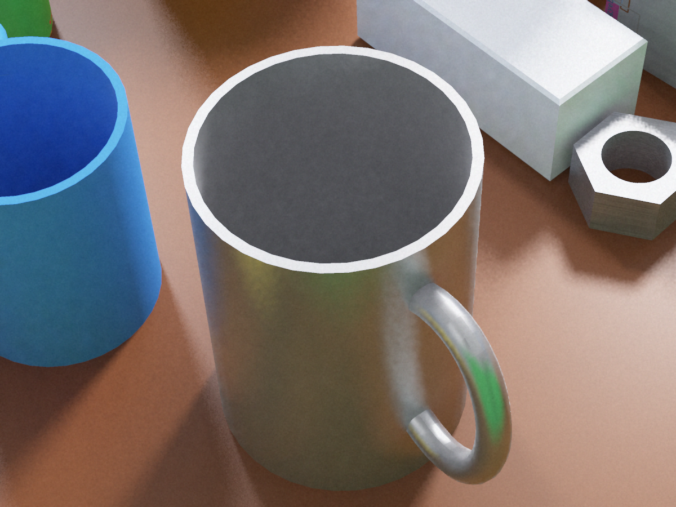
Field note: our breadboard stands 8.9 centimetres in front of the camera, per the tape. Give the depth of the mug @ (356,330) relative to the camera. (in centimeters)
40.2 centimetres.
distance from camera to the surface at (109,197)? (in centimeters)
45.7 centimetres.
